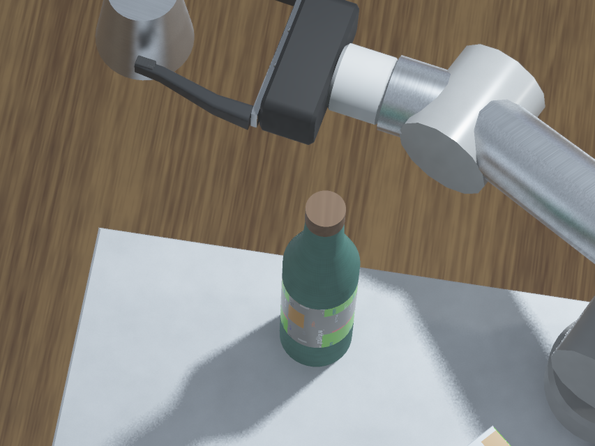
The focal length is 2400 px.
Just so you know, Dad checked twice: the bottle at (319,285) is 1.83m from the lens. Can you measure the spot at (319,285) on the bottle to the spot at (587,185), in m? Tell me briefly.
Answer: The spot at (319,285) on the bottle and the spot at (587,185) are 0.22m apart.
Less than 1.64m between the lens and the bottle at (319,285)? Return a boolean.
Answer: false
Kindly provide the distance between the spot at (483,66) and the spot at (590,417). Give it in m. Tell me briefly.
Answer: Straight-line distance, the spot at (483,66) to the spot at (590,417): 0.29m.
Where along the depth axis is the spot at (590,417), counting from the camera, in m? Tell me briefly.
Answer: The distance from the camera to the spot at (590,417) is 1.91m.
